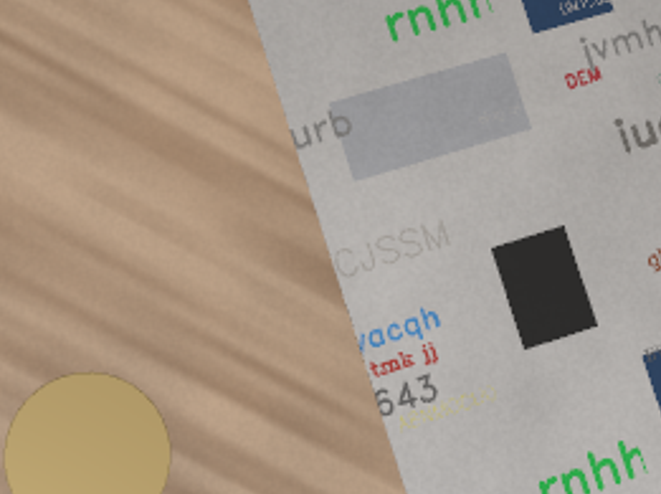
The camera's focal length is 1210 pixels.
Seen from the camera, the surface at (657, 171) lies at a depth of 20.2 centimeters.
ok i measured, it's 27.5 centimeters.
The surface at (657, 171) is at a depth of 27.5 centimeters.
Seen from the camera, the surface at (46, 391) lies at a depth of 23.6 centimeters.
